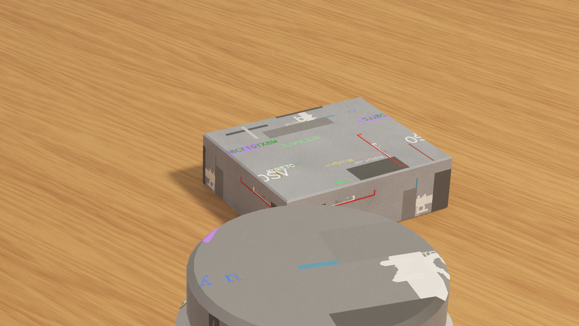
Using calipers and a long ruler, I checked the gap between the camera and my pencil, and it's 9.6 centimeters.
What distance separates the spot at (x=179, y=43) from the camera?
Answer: roughly 80.4 centimeters
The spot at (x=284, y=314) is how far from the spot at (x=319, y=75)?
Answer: roughly 43 centimeters
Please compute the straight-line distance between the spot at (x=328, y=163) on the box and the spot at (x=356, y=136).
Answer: roughly 3.1 centimeters
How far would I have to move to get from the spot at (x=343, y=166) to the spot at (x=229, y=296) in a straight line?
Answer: roughly 26.2 centimeters
